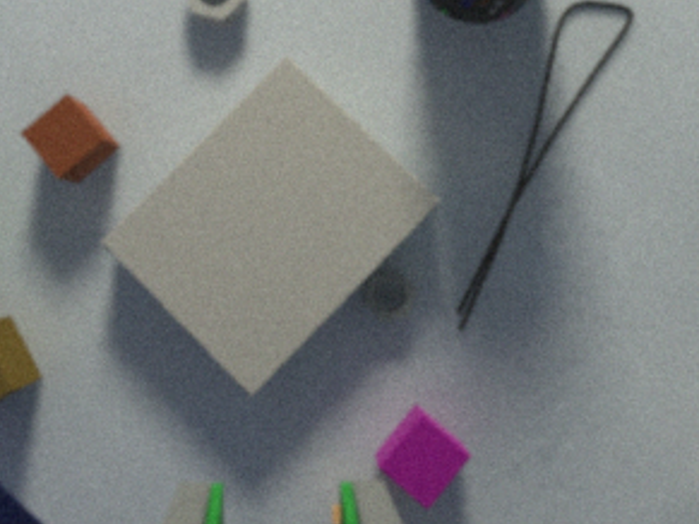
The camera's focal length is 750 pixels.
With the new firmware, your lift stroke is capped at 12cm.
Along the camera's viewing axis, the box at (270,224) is 39.2cm out.
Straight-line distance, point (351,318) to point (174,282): 10.1cm.
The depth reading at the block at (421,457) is 40.1cm.
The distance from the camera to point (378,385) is 42.8cm.
